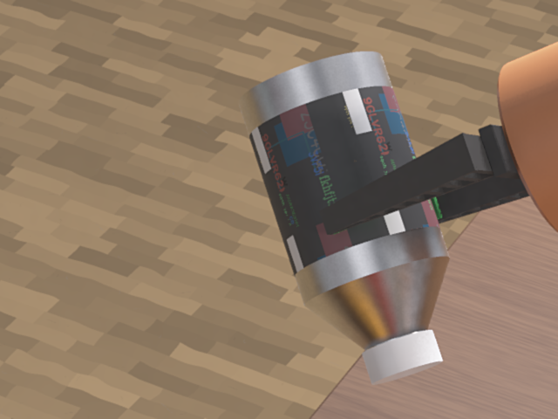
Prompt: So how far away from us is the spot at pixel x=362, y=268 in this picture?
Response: 898 millimeters

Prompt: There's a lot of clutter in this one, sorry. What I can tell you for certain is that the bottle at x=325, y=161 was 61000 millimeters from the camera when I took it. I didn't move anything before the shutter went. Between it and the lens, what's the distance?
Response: 61000 millimeters can't be right. It looks like about 906 millimeters.

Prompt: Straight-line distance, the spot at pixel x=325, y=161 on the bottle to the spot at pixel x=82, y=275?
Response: 1273 millimeters

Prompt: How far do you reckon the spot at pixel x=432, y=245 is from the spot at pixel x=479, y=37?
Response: 1605 millimeters

